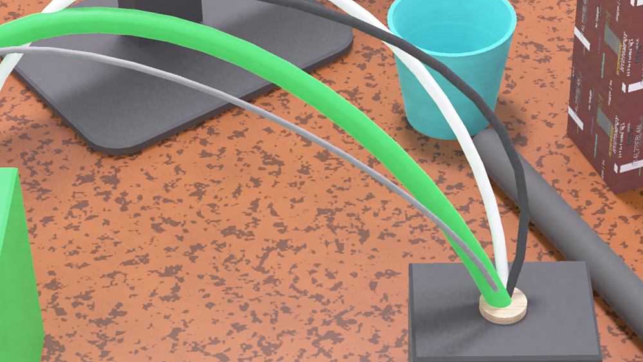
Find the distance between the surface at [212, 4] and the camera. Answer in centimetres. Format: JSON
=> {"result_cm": 140.8}
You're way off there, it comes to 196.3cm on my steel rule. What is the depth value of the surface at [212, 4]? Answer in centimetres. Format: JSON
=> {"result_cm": 196.3}
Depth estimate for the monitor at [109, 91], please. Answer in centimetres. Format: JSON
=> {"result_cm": 185.3}
